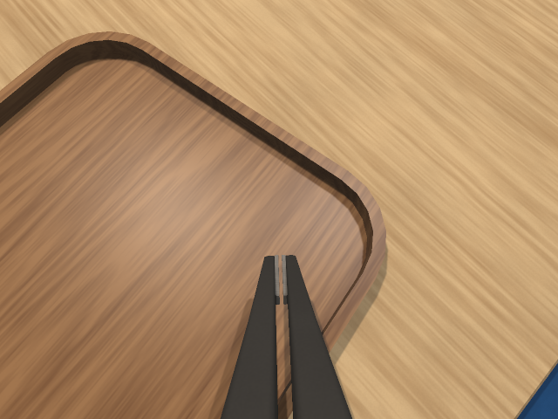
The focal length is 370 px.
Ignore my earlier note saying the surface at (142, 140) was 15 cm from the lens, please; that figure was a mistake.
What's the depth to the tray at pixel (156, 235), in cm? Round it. ~19 cm
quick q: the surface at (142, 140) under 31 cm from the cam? yep
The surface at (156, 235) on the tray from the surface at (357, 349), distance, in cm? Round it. ~12 cm
